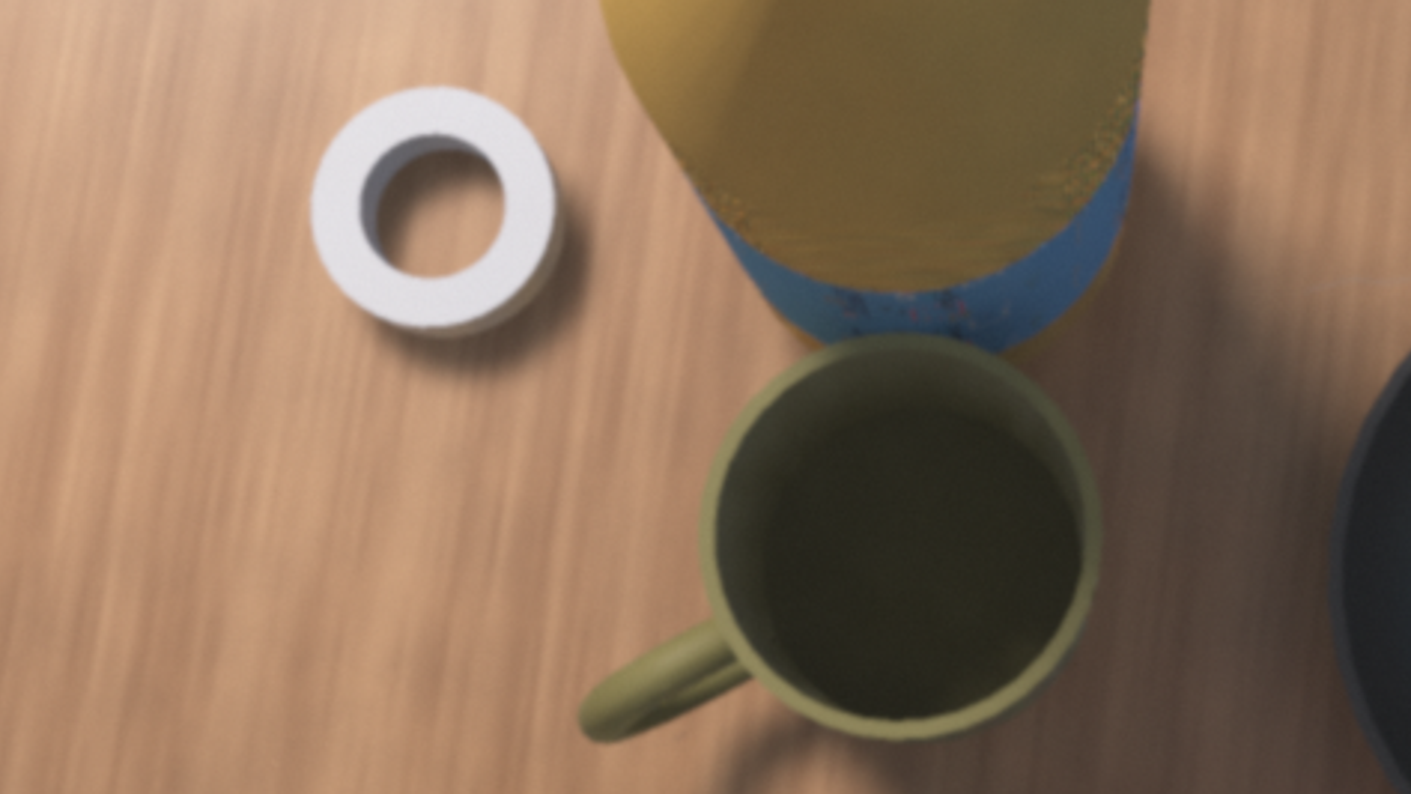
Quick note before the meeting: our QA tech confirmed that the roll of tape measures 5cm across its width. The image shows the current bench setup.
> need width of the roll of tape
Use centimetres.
5 centimetres
